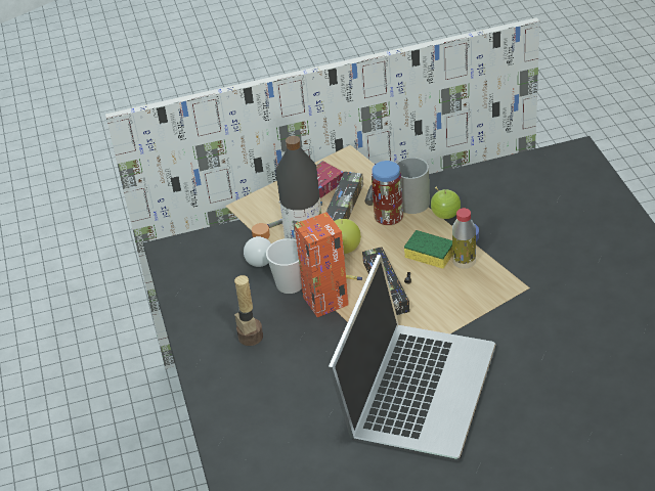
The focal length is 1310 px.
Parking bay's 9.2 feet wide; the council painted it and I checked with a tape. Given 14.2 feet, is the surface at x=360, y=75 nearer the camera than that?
yes
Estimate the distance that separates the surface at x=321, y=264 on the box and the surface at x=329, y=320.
About 0.5 feet apart.
